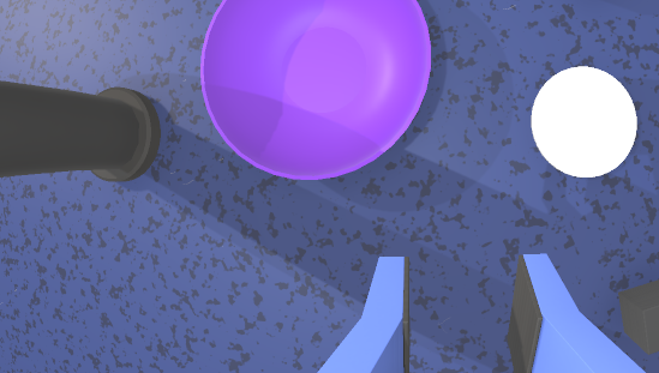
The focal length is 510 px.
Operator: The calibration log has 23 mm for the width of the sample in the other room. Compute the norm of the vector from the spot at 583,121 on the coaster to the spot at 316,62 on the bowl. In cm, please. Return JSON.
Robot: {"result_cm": 23}
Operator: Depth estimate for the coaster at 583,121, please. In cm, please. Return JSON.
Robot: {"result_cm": 37.3}
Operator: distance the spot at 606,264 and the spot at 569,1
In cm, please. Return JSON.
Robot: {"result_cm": 22.8}
